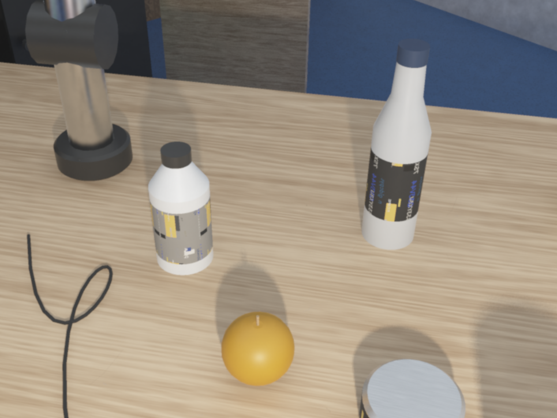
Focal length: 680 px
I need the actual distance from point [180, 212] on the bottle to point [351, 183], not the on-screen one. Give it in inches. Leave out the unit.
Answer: 10.7
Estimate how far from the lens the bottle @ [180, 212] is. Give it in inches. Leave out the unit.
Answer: 26.6
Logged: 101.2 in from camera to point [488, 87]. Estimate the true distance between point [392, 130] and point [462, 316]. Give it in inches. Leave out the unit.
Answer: 7.3
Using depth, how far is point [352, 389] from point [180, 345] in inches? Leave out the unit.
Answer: 6.1
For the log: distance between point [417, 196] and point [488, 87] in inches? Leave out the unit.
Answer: 80.8
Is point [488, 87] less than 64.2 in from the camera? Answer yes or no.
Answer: no
